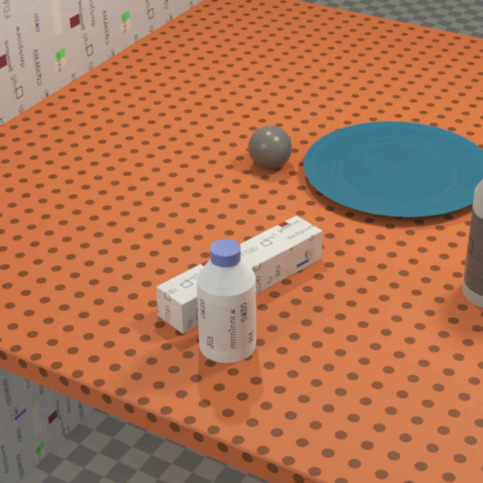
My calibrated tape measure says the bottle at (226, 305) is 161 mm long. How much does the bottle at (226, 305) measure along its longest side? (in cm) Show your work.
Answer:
Actual size = 16.1 cm (given)
No estimate is needed, so the answer is 16.1 cm.
